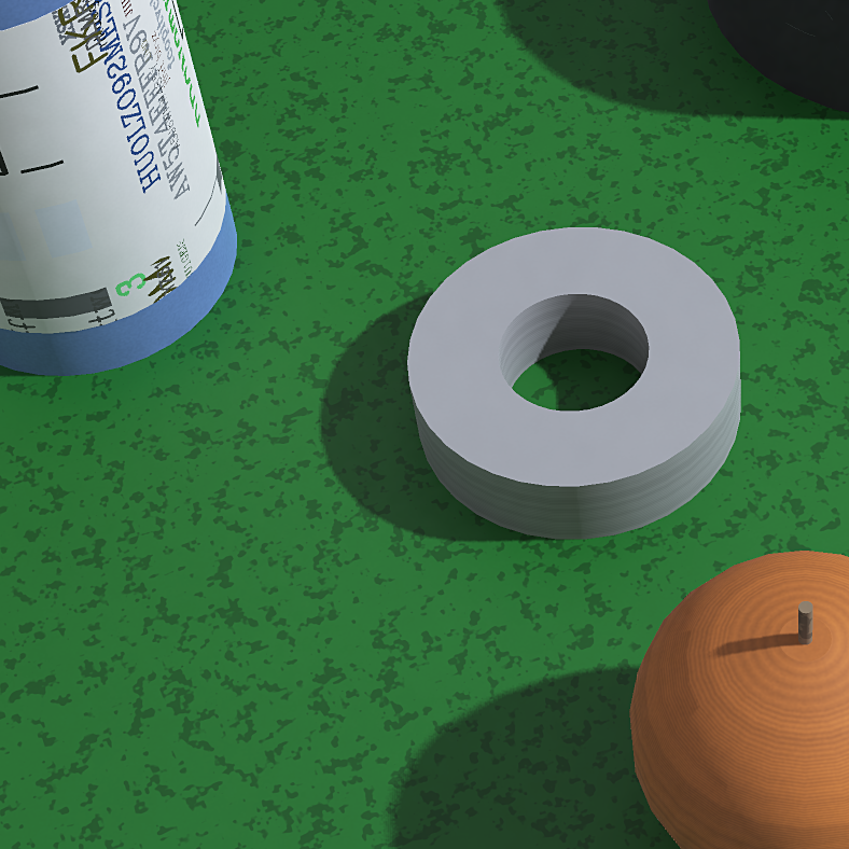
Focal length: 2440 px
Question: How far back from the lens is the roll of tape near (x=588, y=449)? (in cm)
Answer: 50 cm

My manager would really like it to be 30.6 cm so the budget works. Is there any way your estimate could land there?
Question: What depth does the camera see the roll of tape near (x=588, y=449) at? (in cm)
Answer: 50 cm

